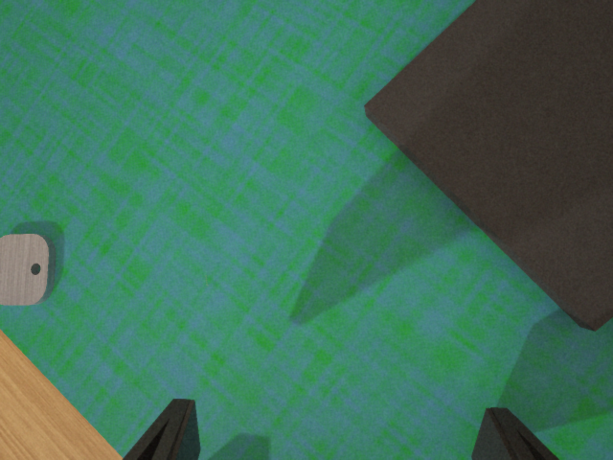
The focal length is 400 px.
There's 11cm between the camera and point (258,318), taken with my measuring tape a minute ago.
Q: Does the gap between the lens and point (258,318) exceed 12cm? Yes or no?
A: No.
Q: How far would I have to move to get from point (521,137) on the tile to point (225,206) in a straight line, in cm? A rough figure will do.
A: 8
